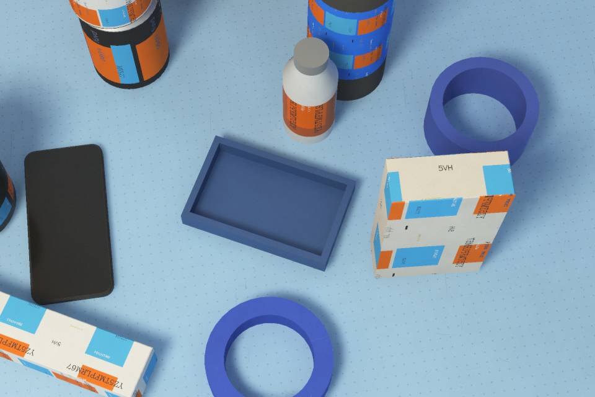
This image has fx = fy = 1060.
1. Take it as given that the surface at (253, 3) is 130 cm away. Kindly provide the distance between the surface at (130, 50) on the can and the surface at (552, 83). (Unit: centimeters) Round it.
49 cm
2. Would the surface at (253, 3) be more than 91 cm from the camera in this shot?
yes
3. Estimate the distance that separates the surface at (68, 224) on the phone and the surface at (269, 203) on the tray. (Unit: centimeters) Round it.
22 cm
